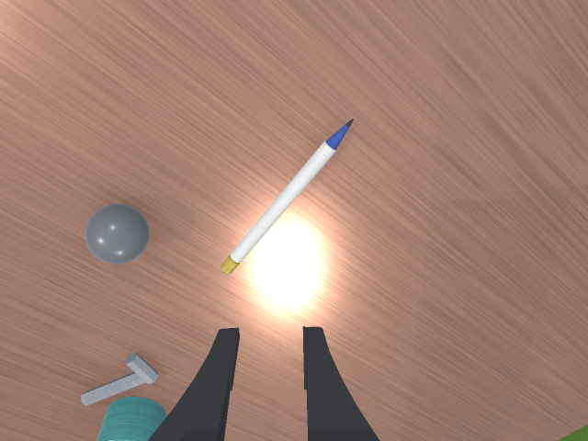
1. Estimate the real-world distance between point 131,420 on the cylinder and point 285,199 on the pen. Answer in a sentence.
Measured point to point, point 131,420 on the cylinder and point 285,199 on the pen are 0.187 metres apart.
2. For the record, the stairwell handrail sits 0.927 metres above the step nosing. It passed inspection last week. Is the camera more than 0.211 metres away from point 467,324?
yes
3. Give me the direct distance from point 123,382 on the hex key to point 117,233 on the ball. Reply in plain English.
Straight-line distance, point 123,382 on the hex key to point 117,233 on the ball: 0.133 metres.
